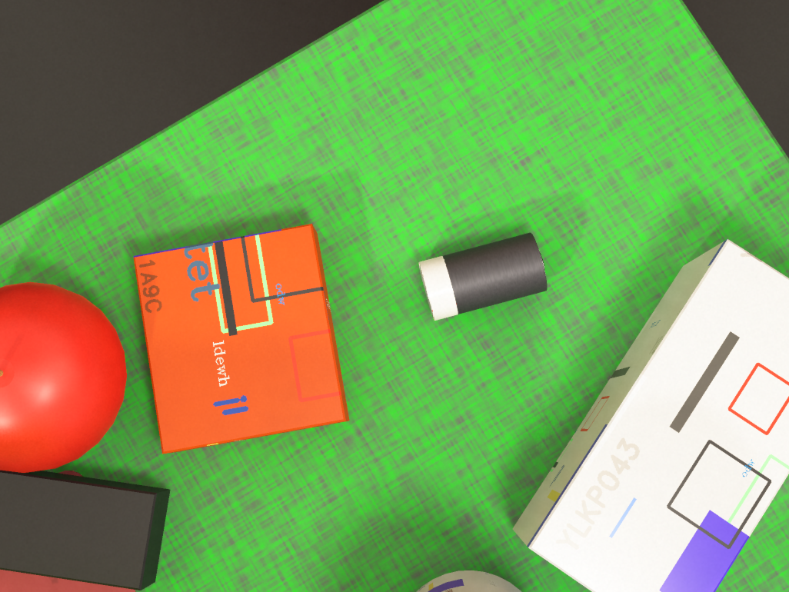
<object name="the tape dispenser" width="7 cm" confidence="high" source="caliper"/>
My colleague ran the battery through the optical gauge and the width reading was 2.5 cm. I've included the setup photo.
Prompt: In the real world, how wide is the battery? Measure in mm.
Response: 25 millimeters

